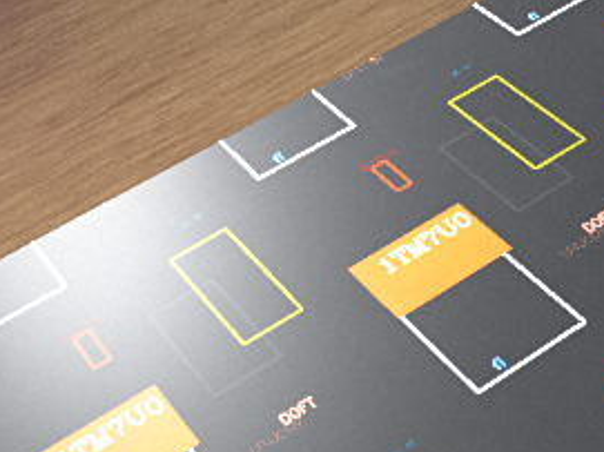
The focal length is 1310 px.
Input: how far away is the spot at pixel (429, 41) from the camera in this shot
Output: Around 28.9 in.
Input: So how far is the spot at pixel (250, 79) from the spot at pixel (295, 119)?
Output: Around 55.4 in.
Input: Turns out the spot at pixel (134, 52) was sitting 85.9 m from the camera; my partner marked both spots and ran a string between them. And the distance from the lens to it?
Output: It looks closer to 85.9 in, so I'd double-check that 85.9 m.
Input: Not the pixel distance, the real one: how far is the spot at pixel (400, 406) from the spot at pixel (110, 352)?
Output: Around 5.4 in.
